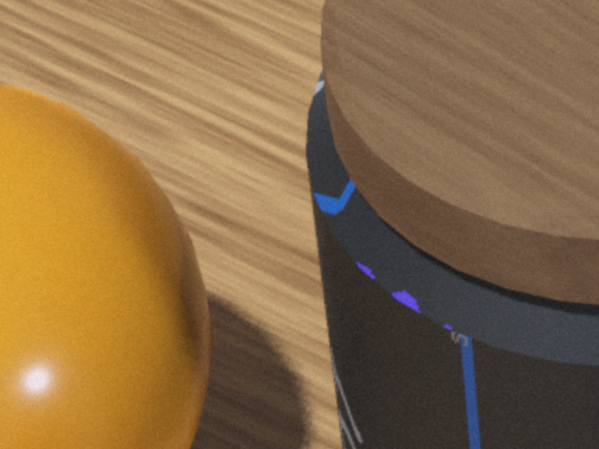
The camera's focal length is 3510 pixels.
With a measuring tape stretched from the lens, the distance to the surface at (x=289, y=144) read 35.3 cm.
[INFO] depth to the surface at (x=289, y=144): 35.3 cm
